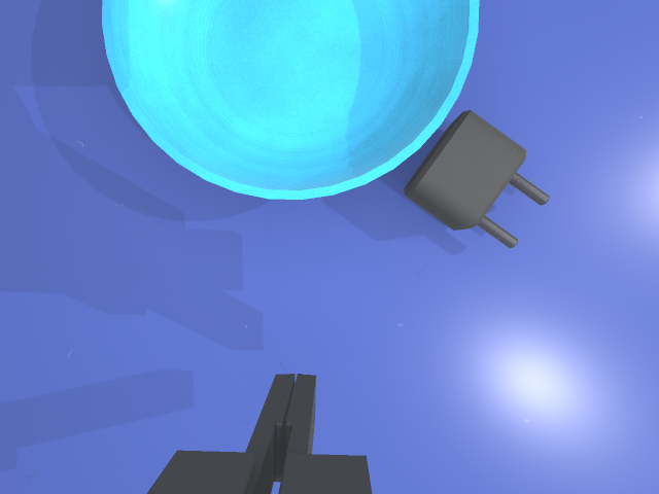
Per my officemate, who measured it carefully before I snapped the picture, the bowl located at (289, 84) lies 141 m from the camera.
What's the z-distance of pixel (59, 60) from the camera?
146 mm.
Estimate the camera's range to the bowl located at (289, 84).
That 141 m doesn't fit this picture. I'd estimate 141 mm.
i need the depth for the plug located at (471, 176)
122 mm.
